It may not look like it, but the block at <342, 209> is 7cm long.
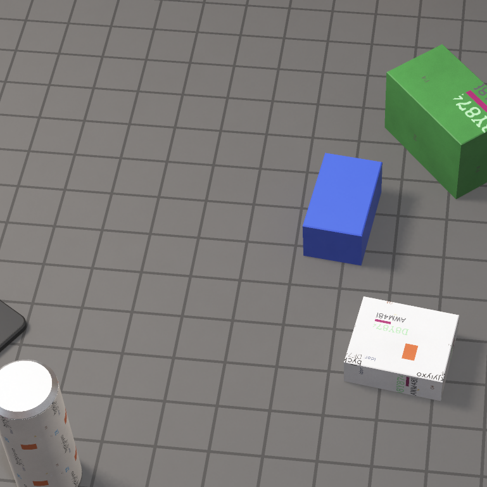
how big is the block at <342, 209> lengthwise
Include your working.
Physical size: about 7.0 cm (as stated)
No estimate is needed, so the answer is 7.0 cm.
